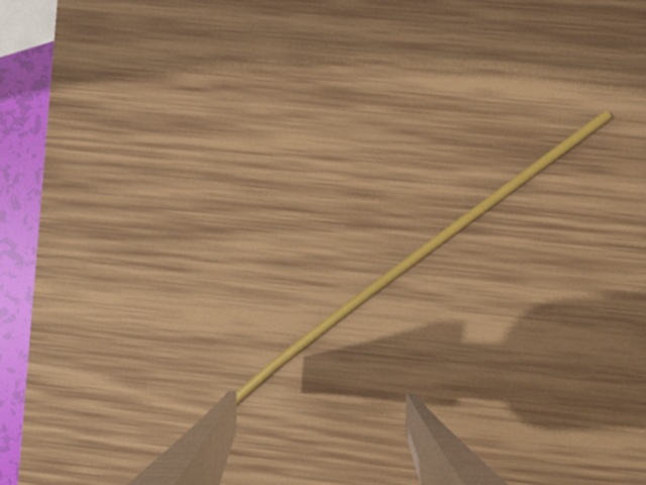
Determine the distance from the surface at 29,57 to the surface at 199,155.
99 millimeters

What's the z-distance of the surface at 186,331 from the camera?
193 millimeters

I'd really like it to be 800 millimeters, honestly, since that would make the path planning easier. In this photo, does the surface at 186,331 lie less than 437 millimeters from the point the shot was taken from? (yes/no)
Yes

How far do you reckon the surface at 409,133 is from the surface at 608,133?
92 millimeters

